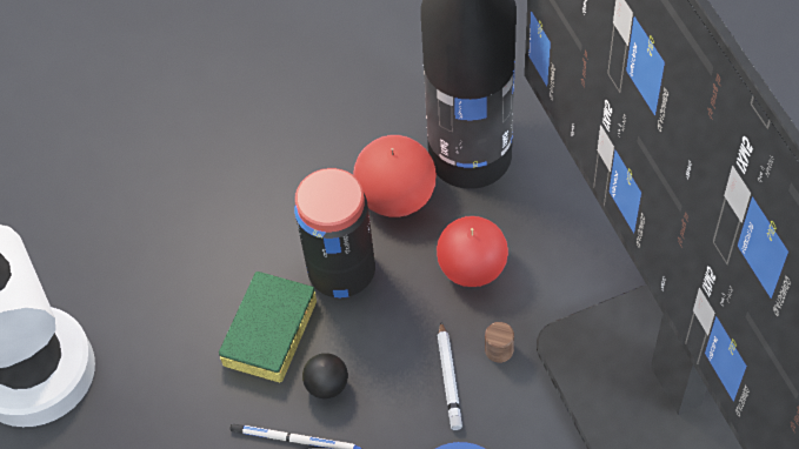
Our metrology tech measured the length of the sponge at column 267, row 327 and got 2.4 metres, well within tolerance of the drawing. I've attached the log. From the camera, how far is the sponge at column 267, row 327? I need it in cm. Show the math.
2.4 metres can't be right, so I'll go by the picture.
Real span ≈ 9.8 cm
Edges: (247, 373), (287, 280)
Apparent span = √((287 - 247)² + (373 - 280)²) = 101 px
Focal length ≈ 1410 px
Distance from the camera = focal length × real span / apparent span = 1410 × 9.8 / 101 = 136.8 cm
